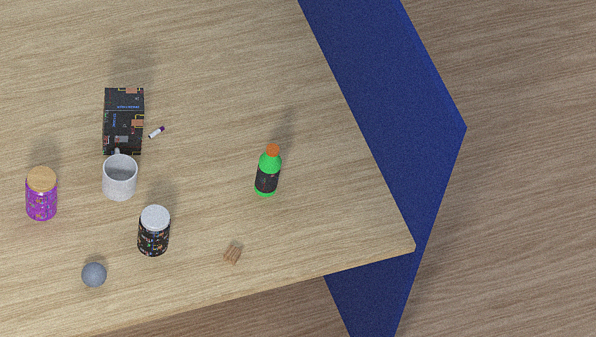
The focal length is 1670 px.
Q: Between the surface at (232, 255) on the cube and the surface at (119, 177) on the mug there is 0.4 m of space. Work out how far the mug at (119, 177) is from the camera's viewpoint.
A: 4.6 m.
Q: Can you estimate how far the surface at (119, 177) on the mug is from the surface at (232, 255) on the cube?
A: 0.4 m.
